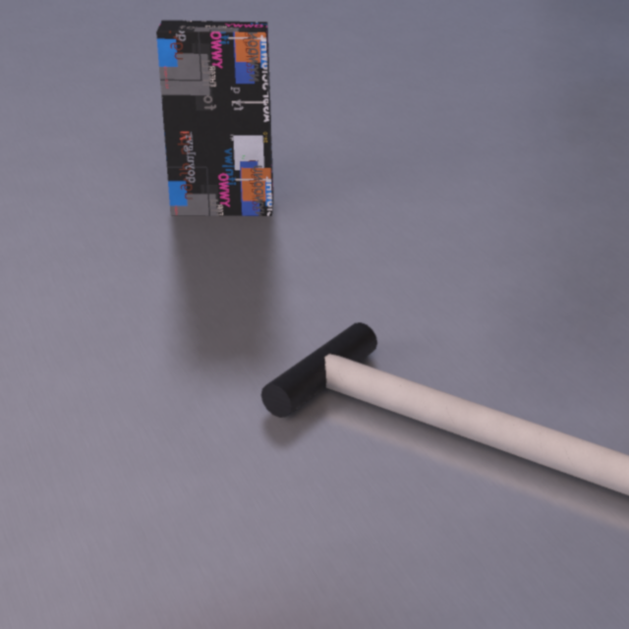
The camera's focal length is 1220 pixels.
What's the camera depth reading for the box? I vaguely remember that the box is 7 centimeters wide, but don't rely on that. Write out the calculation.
Physical size ≈ 9.8 cm
Edges: (163, 119), (270, 116)
Size in the image = √((270 - 163)² + (119 - 116)²) = 107 px
Depth = focal length × physical size / size in the image = 1220 × 9.8 / 107 = 111.7 cm
